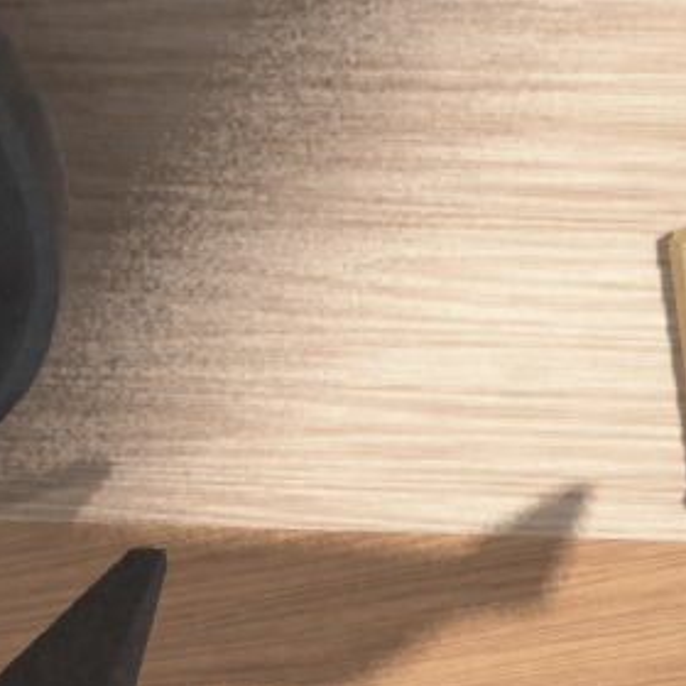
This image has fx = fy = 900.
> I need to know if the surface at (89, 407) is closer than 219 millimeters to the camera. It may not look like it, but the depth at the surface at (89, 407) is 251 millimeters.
nope
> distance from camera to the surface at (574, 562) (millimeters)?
~273 millimeters
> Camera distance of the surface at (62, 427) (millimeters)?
~256 millimeters
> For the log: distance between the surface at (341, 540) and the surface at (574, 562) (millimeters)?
~71 millimeters
